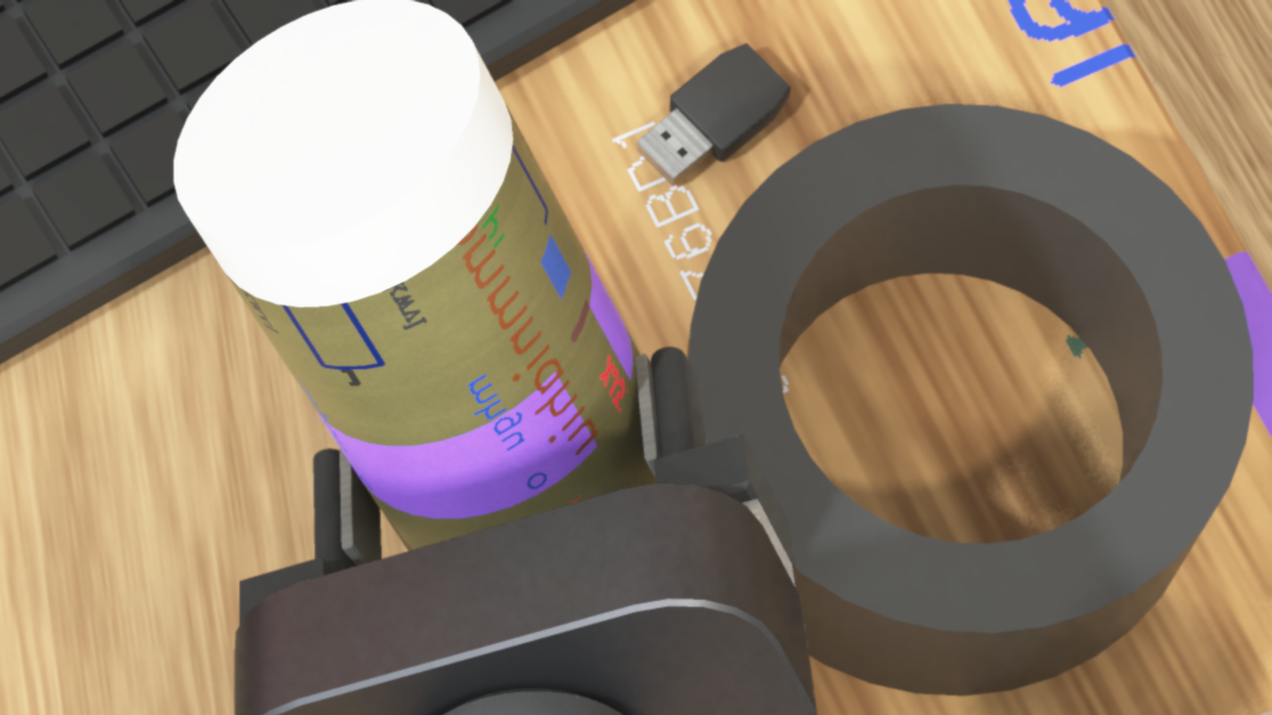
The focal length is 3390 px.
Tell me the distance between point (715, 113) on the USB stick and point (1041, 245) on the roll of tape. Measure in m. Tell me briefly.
Just about 0.08 m.
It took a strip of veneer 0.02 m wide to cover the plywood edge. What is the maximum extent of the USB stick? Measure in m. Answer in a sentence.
I'd say 0.03 m.
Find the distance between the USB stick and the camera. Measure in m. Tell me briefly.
0.74 m.
